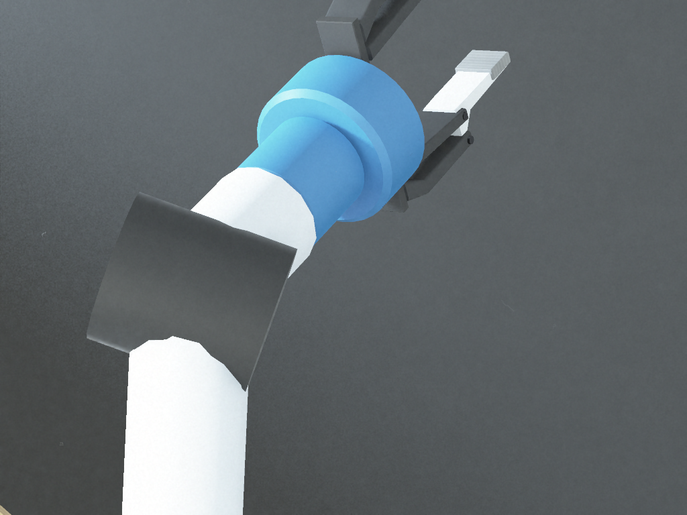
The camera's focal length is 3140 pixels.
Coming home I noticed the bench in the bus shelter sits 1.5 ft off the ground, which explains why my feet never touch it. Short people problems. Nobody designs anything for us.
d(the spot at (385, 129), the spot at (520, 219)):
3.1 ft
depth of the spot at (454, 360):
8.2 ft
